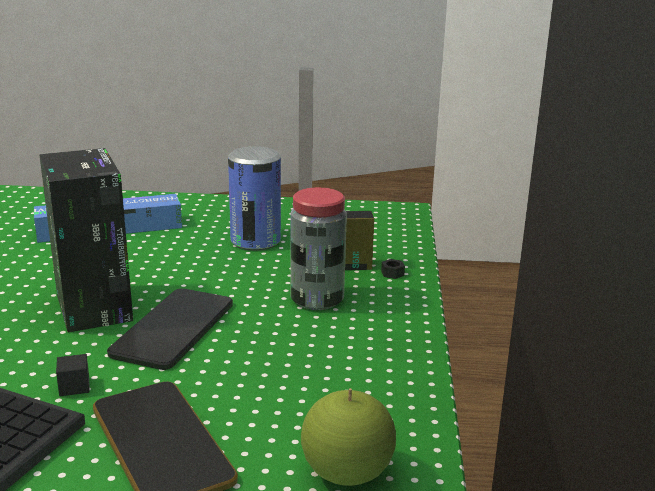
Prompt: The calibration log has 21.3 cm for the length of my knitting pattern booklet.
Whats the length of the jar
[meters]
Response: roughly 0.135 m

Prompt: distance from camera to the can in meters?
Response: roughly 1.036 m

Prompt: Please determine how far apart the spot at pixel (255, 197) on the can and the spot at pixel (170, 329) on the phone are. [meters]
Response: roughly 0.238 m

